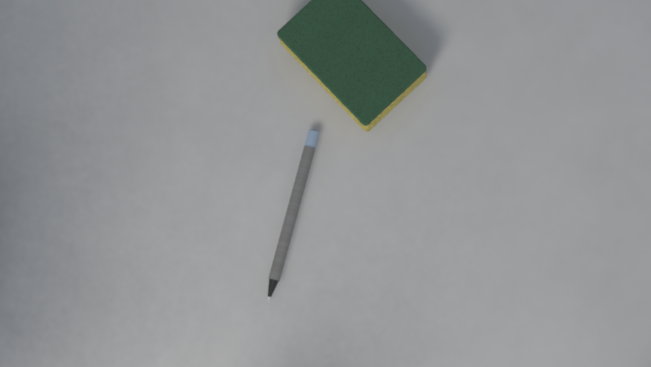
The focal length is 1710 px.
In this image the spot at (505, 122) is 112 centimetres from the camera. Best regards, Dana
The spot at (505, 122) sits 112 centimetres from the camera.
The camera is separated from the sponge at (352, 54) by 111 centimetres.
